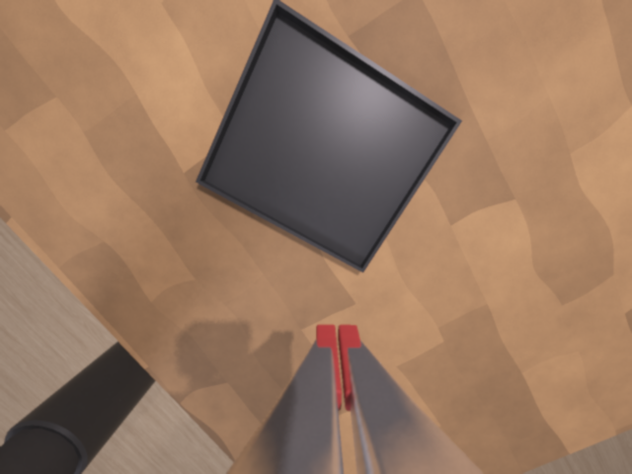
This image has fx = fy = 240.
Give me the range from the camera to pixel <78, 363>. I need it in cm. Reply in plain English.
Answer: It's about 105.5 centimeters away.
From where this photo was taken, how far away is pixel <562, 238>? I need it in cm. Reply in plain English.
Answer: Roughly 22.1 centimeters.
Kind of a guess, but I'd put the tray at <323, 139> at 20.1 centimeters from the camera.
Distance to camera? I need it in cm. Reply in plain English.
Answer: It's roughly 20 centimeters from the lens.
